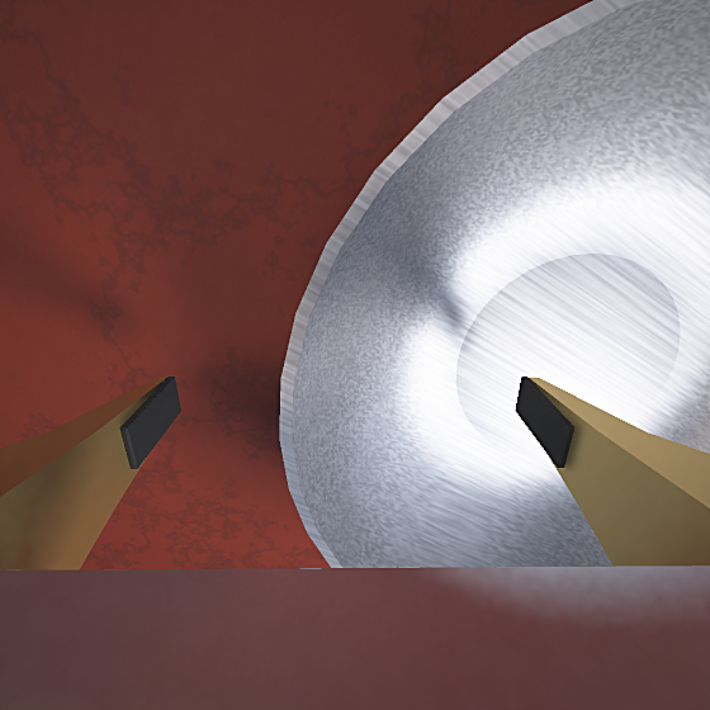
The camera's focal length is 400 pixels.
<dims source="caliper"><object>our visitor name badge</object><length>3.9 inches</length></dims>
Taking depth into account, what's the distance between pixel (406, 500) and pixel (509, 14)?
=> 5.9 inches.
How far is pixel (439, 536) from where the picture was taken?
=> 5.9 inches.
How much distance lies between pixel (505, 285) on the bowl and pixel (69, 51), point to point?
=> 5.5 inches.
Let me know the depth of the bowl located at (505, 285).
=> 5.1 inches.
